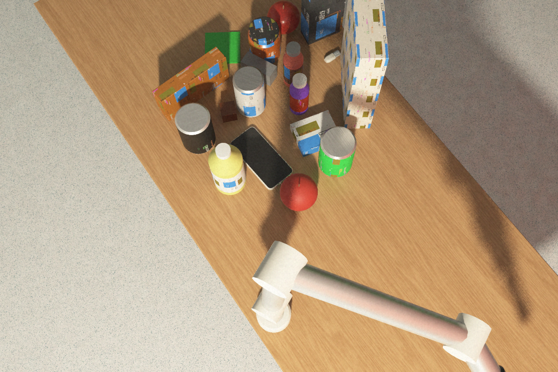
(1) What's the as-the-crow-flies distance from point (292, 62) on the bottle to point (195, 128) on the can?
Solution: 25.3 cm
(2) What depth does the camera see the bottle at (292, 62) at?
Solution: 139 cm
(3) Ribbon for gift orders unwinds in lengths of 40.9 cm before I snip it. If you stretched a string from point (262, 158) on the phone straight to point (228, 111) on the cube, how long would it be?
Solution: 12.8 cm
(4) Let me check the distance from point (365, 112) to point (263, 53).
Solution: 27.1 cm
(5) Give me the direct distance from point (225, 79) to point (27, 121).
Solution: 101.6 cm
